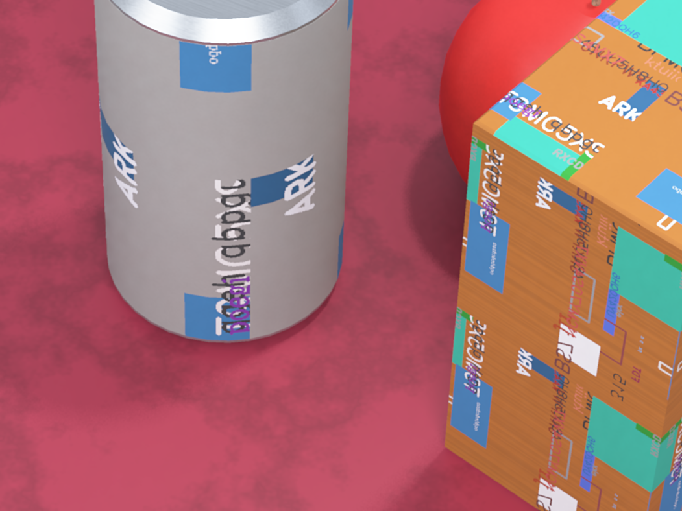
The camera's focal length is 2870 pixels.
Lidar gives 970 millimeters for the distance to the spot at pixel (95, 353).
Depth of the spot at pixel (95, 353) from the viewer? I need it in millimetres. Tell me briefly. Relative to the camera, the spot at pixel (95, 353) sits at a depth of 970 millimeters.
